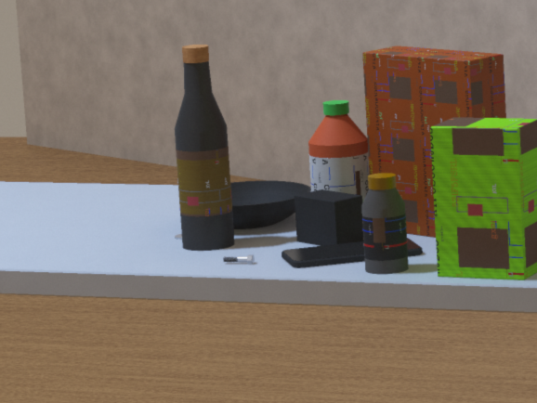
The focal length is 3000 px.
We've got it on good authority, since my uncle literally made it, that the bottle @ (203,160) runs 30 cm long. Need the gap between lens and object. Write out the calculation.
True size = 30.0 cm (from the question)
Endpoints: (194, 44), (209, 250)
Size in pixels = √((209 − 194)² + (250 − 44)²) = 207 px
Distance = focal length × true size / size in pixels = 3000 × 30.0 / 207 = 434.8 cm
